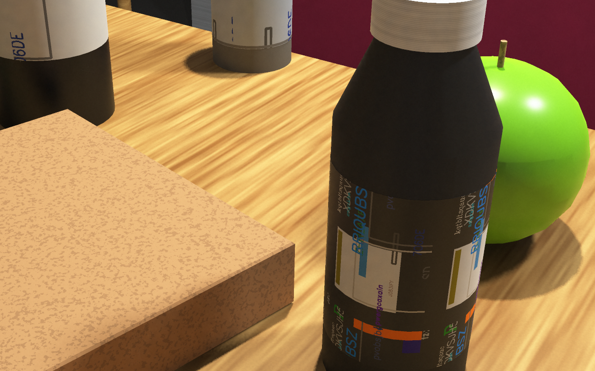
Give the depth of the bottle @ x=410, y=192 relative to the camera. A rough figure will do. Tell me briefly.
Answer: The camera sees the bottle @ x=410, y=192 at a depth of 23 centimeters.
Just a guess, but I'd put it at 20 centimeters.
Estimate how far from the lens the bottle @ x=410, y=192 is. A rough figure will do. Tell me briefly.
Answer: Relative to the camera, the bottle @ x=410, y=192 sits at a depth of 23 centimeters.
